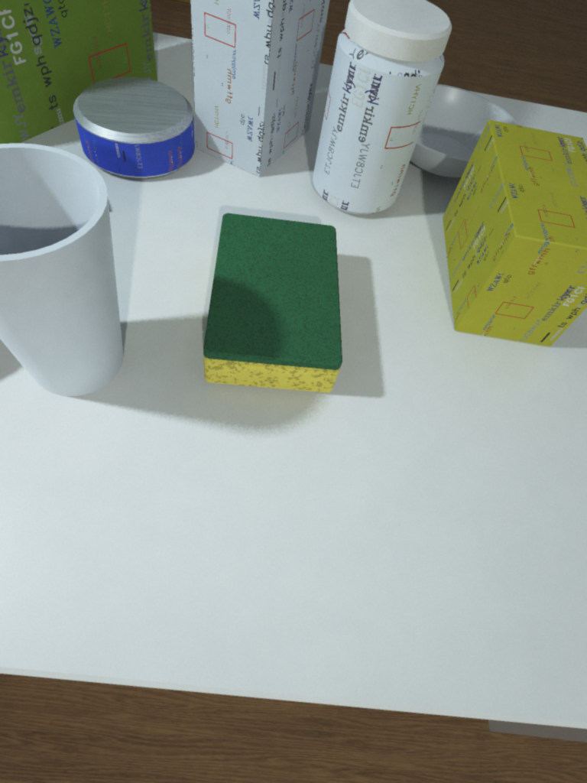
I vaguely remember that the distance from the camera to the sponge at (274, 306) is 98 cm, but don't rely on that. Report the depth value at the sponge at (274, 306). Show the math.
Physical span ≈ 7.3 cm
Opposite edges: (211, 297), (339, 308)
Apparent span = sqrt((339 - 211)^2 + (308 - 297)^2) = 128 px
Focal length ≈ 480 px
Depth = focal length * physical span / apparent span = 480 * 7.3 / 128 = 27.4 cm
